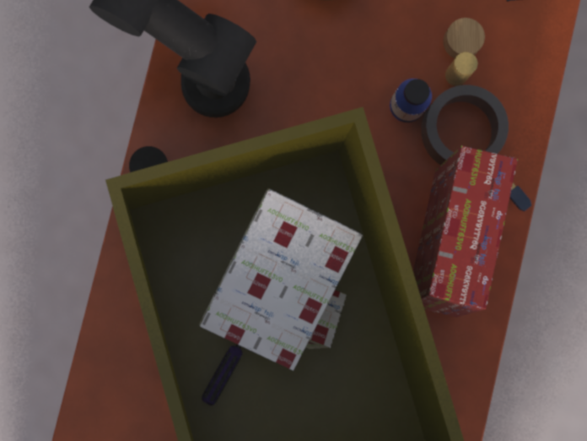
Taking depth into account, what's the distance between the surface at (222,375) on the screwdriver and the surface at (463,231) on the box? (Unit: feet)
1.2 ft
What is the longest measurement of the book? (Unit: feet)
0.6 ft
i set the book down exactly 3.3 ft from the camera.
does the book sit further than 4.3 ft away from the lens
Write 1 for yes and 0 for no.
0
